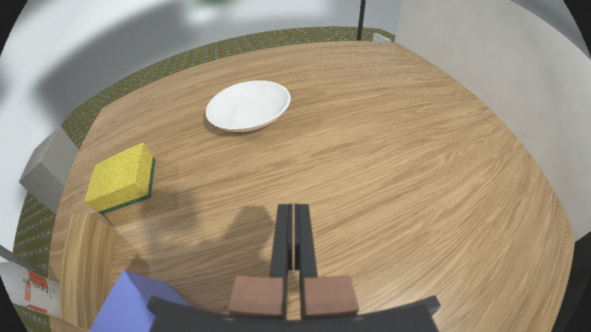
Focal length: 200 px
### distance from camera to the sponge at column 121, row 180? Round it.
roughly 15 cm

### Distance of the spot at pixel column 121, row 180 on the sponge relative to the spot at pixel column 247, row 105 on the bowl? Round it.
roughly 19 cm

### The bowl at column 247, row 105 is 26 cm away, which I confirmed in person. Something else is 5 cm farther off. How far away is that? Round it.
31 cm

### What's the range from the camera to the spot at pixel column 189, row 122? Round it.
roughly 25 cm

